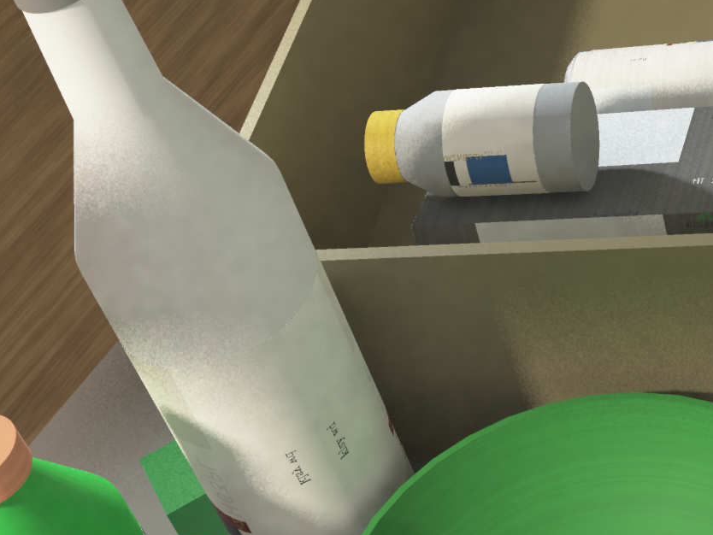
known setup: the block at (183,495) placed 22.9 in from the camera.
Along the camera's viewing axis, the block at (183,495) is 22.9 in out.
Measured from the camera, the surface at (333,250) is 21.2 in away.
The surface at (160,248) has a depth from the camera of 18.1 in.
